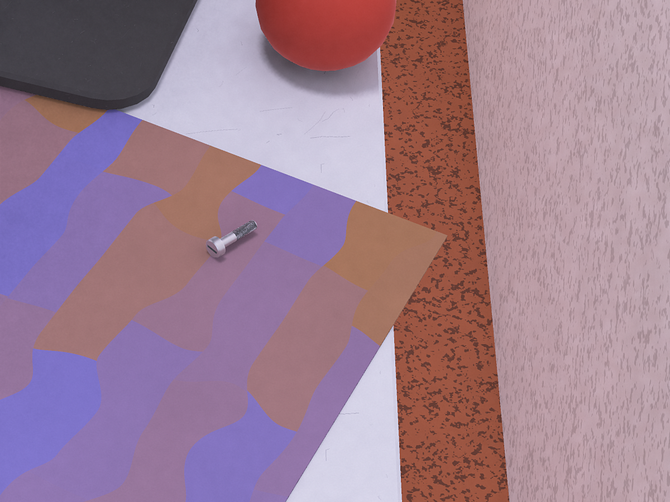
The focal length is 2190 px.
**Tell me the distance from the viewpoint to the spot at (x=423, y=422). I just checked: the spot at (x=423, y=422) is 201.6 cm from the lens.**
201.6 cm

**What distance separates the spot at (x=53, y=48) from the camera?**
around 109.9 cm

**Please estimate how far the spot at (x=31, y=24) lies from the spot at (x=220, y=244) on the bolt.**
around 18 cm

